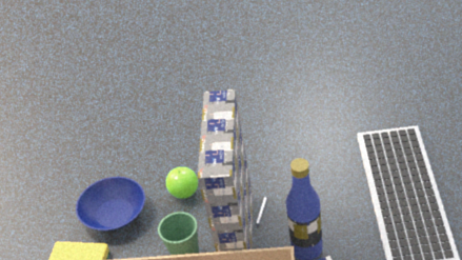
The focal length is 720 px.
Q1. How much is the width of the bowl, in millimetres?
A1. 132 millimetres.

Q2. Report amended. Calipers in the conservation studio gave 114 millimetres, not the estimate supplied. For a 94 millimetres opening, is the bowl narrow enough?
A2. No.

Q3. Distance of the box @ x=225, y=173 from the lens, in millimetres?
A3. 963 millimetres.

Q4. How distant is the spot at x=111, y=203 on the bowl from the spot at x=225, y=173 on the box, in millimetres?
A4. 380 millimetres.

